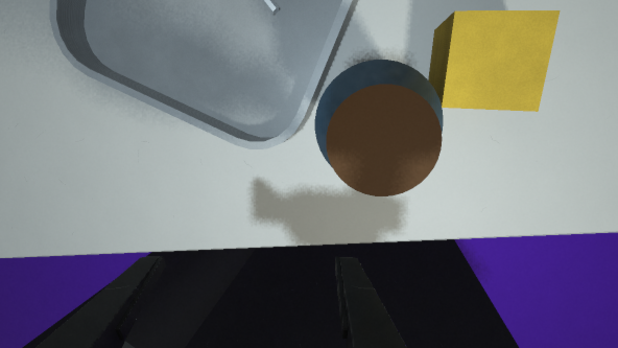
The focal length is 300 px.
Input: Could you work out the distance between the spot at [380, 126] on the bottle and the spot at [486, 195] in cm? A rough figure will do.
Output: Approximately 18 cm
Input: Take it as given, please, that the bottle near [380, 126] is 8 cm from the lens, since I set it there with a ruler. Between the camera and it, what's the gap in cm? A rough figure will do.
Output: 8 cm
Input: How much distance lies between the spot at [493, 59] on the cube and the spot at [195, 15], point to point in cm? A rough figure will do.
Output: Approximately 20 cm
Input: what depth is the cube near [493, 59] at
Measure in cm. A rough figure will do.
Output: Approximately 16 cm
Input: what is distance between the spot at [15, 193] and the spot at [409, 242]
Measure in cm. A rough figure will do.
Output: Approximately 78 cm
